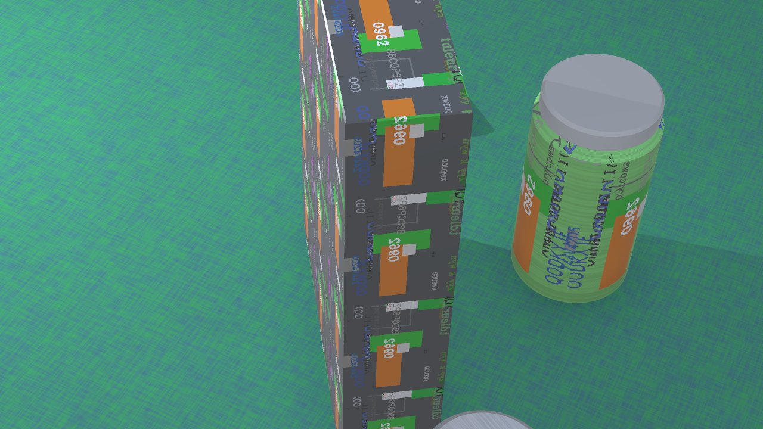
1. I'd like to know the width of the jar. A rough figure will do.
0.07 meters
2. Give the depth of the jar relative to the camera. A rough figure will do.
0.74 meters
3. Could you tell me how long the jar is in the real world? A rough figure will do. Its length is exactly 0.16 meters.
0.16 meters
